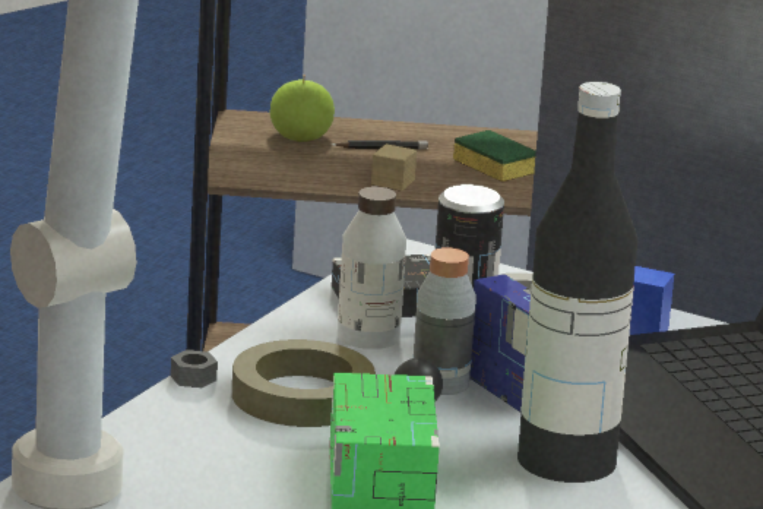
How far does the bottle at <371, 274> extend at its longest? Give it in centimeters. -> 13
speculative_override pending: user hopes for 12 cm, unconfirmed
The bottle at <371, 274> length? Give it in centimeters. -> 13
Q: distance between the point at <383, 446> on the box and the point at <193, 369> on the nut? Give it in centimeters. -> 26
